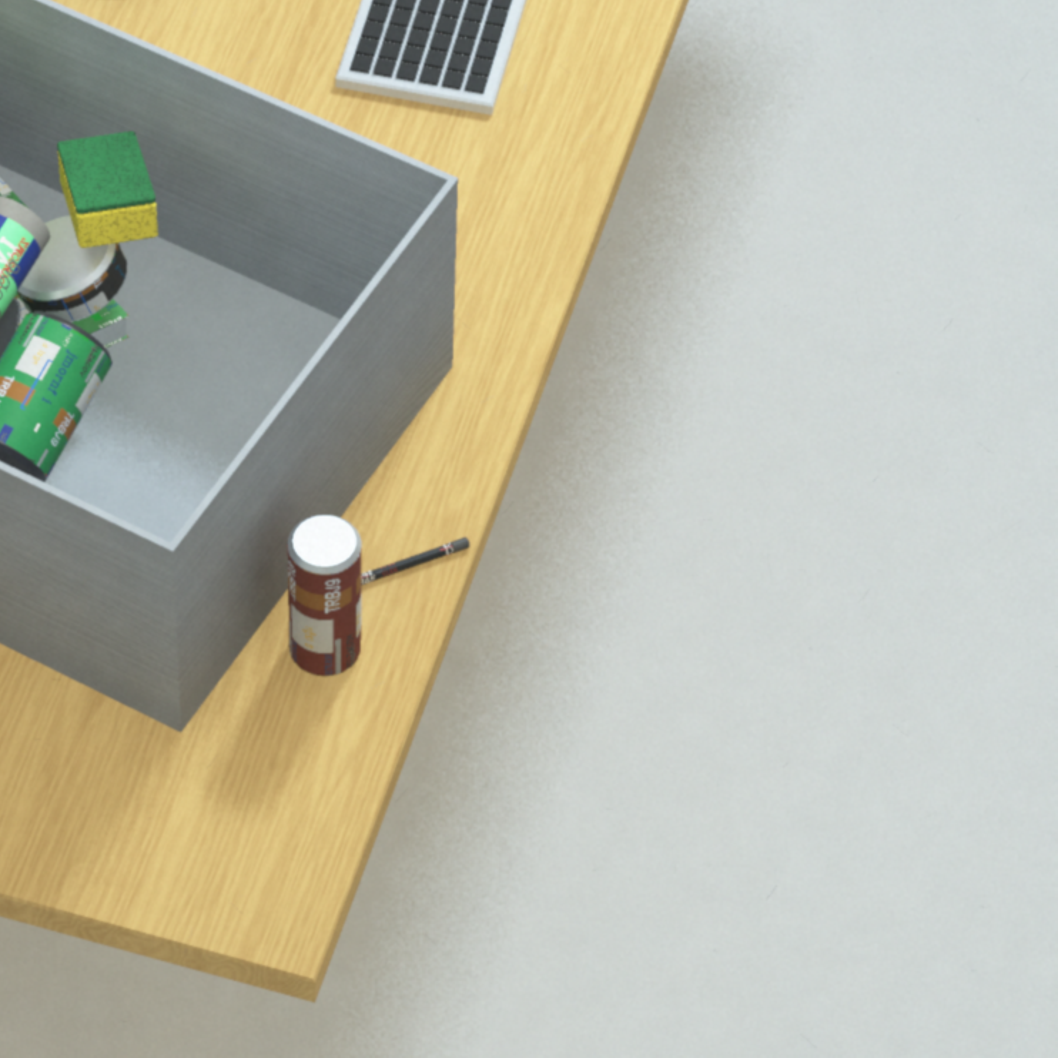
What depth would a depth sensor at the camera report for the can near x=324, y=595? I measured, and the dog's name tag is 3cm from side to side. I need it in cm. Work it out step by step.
Physical size ≈ 5.1 cm
Opposite edges: (288, 595), (360, 595)
Apparent size = 360 - 288 = 72 px
Focal length ≈ 4860 px
Distance from the camera = focal length · physical size / apparent size = 4860 · 5.1 / 72 = 344.2 cm
